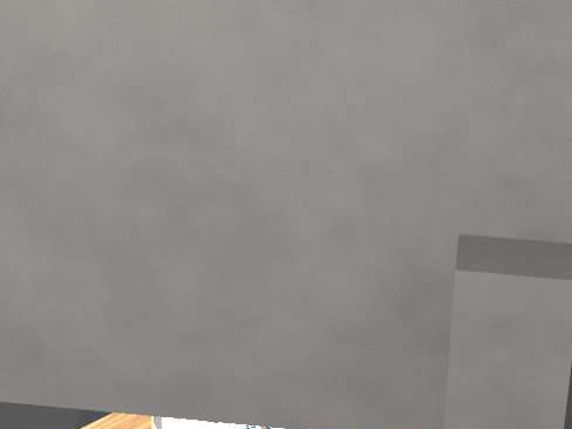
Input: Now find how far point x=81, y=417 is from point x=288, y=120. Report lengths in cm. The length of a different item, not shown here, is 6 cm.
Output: 125.9
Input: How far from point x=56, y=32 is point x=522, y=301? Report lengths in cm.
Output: 23.6
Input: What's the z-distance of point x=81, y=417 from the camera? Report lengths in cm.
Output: 221.2
